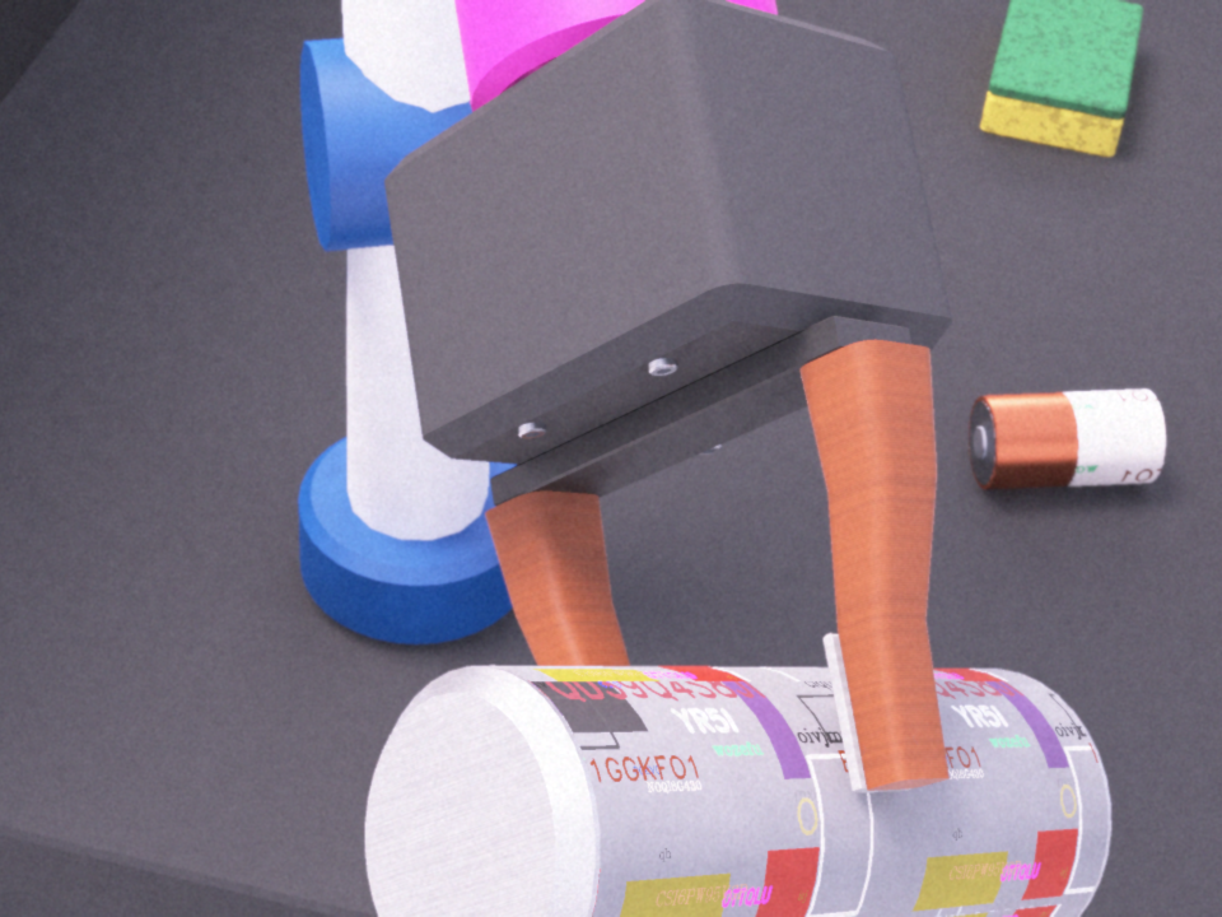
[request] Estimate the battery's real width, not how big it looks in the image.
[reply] 3.2 cm
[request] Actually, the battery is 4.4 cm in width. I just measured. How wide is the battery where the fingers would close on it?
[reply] 4.4 cm
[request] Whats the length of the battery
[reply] 9.2 cm
